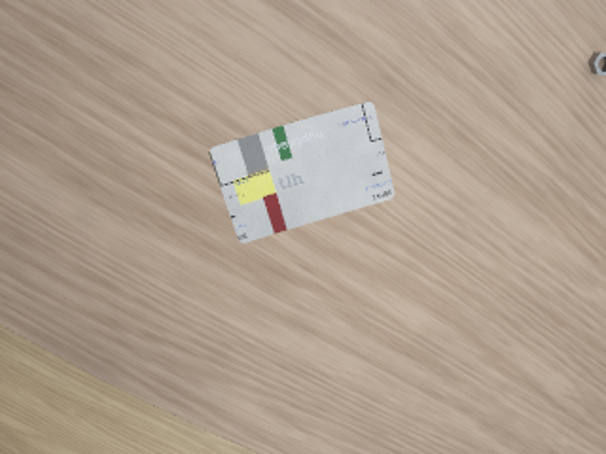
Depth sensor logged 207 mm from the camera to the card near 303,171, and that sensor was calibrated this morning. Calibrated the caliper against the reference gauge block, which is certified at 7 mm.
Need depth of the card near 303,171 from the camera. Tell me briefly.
Depth: 207 mm.

